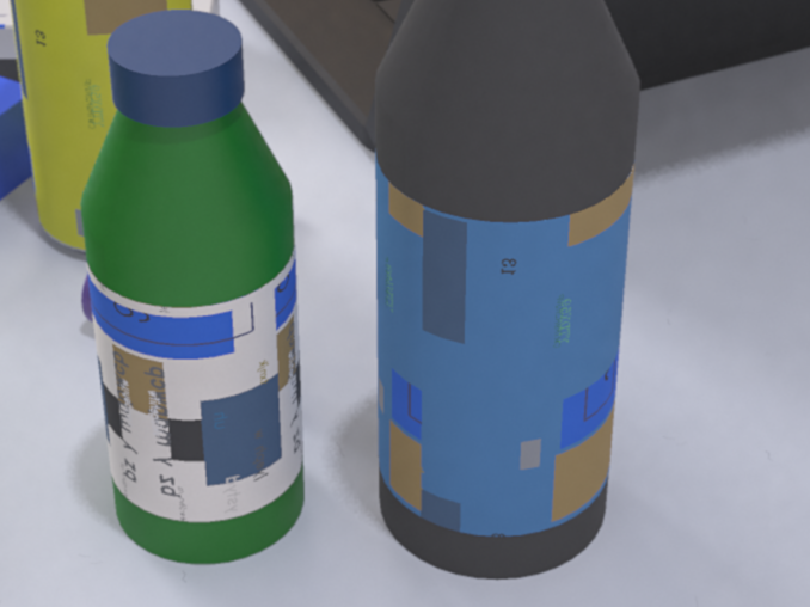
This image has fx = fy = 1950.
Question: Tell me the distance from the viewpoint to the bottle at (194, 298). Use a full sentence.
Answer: The bottle at (194, 298) has a depth from the camera of 445 mm.

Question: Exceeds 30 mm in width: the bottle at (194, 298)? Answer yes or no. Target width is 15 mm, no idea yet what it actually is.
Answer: yes

